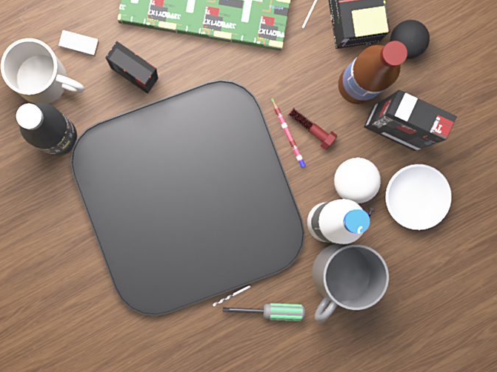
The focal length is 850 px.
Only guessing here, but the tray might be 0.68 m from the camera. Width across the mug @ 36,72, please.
0.102 m

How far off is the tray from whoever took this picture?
1.283 m

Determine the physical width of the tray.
0.298 m

